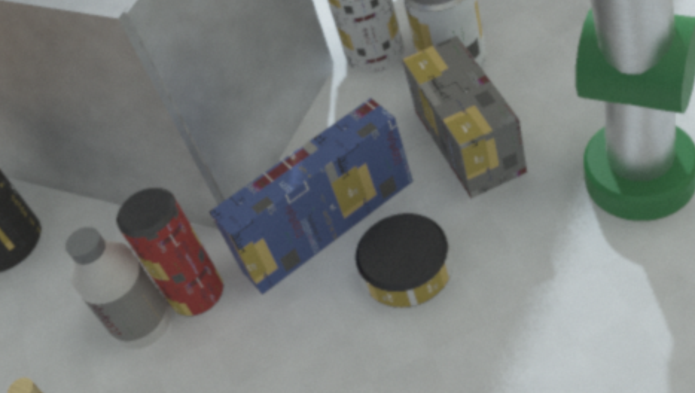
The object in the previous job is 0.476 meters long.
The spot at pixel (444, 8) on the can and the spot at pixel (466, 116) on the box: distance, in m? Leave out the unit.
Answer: 0.126
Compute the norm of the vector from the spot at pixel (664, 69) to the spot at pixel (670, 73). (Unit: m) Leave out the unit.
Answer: 0.006
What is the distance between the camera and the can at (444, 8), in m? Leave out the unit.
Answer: 0.97
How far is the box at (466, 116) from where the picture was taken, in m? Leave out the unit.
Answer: 0.913
